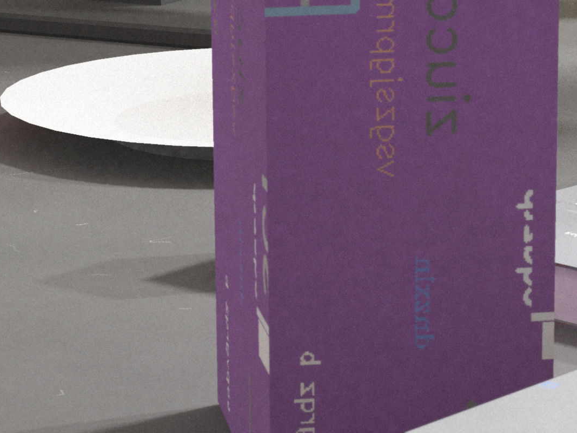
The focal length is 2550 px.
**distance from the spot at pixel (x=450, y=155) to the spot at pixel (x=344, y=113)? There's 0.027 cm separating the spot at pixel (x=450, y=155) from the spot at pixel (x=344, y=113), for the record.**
I think there's been a mix-up: it looks like 0.027 meters, not 0.027 cm.

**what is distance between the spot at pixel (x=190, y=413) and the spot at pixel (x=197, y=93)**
0.425 meters

